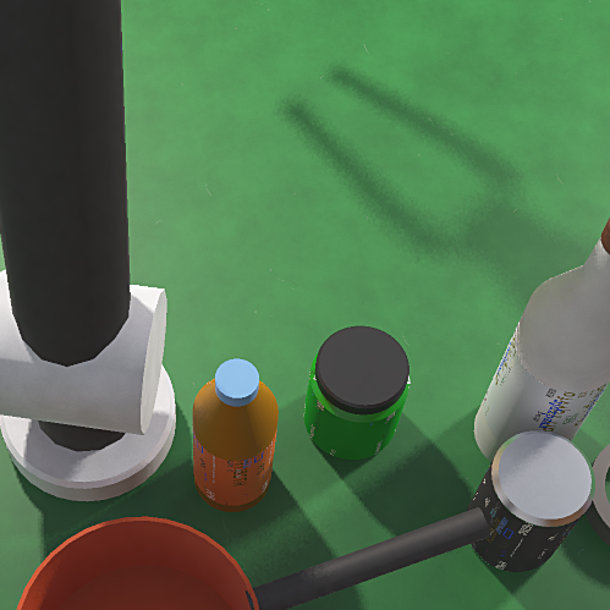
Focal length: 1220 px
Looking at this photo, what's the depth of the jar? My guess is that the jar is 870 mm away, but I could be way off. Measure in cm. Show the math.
True span ≈ 7.4 cm
Edges: (308, 384), (404, 400)
Span in the image = √((404 - 308)² + (400 - 384)²) = 97 px
Distance from the camera = focal length · true span / span in the image = 1220 · 7.4 / 97 = 93.1 cm
